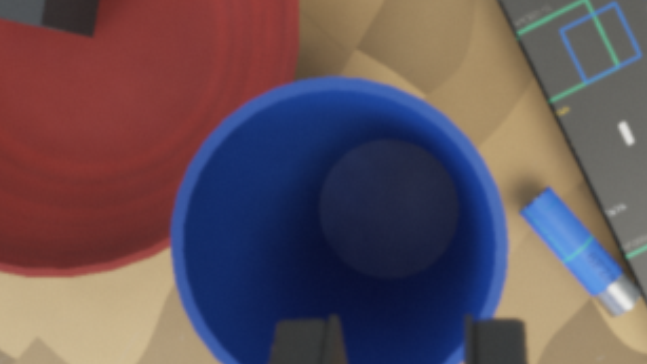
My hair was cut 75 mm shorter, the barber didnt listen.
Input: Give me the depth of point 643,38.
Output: 255 mm
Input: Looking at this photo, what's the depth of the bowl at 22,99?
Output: 313 mm
